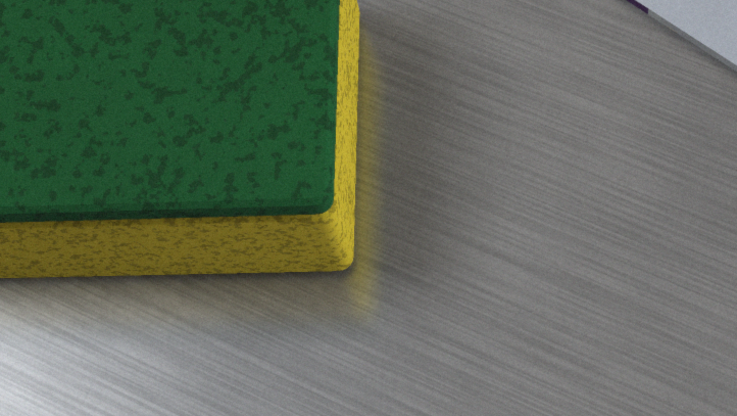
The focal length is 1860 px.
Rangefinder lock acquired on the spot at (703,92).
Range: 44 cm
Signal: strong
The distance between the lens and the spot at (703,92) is 44 cm.
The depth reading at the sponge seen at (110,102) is 40.9 cm.
